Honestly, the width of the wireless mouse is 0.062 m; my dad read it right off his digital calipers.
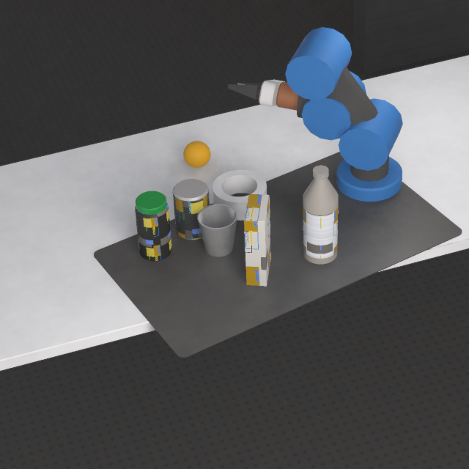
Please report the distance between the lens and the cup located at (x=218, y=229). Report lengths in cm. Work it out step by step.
Physical span: about 6.8 cm
Edge pixels: (201, 230), (234, 230)
Apparent span = 234 - 201 = 33 px
Focal length: about 1330 px
Depth = focal length * physical span / apparent span = 1330 * 6.8 / 33 = 274.1 cm
